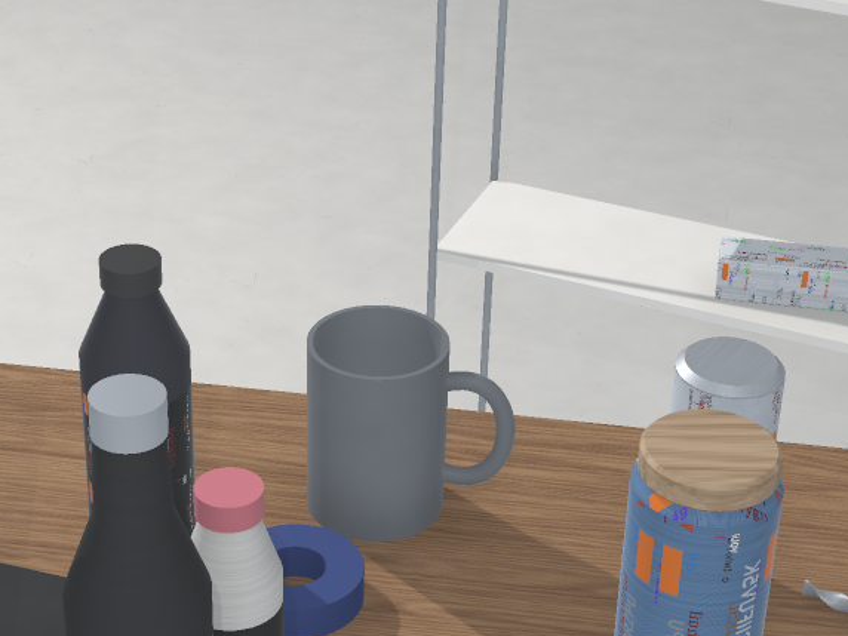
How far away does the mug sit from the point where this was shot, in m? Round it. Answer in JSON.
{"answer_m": 1.07}
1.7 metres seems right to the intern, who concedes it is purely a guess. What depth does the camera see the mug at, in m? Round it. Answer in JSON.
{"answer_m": 1.07}
